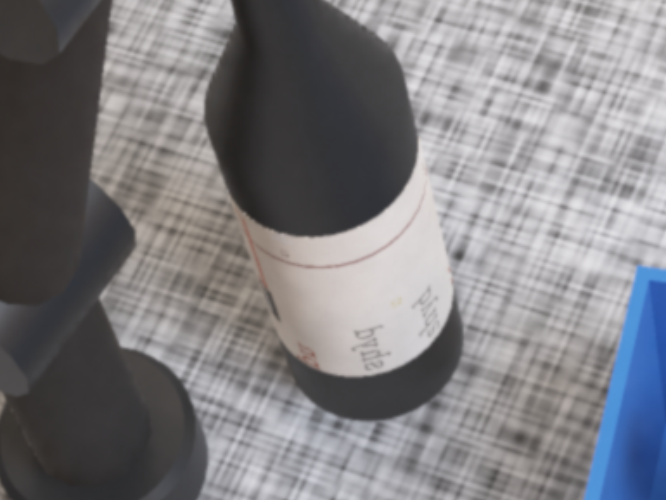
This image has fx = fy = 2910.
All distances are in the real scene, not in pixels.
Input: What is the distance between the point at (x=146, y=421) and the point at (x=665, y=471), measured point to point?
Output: 0.211 m.
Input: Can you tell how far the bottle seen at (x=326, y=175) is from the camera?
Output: 1.052 m.
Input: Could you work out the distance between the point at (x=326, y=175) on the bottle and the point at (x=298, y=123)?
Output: 0.025 m.
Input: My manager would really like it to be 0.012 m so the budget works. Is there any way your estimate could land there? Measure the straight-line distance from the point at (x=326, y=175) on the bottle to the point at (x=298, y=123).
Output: 0.025 m.
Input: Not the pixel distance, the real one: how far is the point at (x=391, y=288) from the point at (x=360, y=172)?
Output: 0.085 m.
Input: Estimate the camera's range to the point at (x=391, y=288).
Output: 1.129 m.
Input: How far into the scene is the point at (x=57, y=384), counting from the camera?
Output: 1.105 m.
